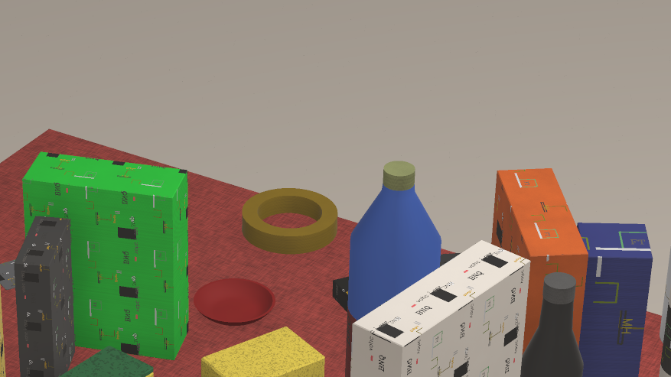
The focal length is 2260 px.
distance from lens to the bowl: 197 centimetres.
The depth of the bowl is 197 centimetres.
